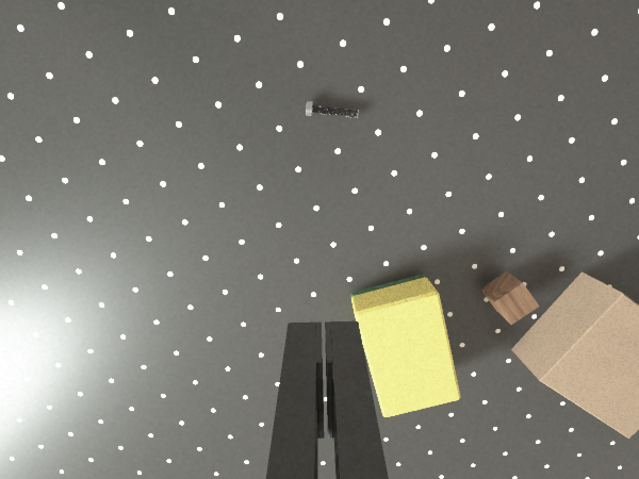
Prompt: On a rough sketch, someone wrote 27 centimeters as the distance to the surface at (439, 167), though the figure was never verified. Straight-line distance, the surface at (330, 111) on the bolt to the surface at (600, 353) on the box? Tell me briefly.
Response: approx 26 centimeters

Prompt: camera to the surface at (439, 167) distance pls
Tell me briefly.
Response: 27.3 centimeters from the camera.

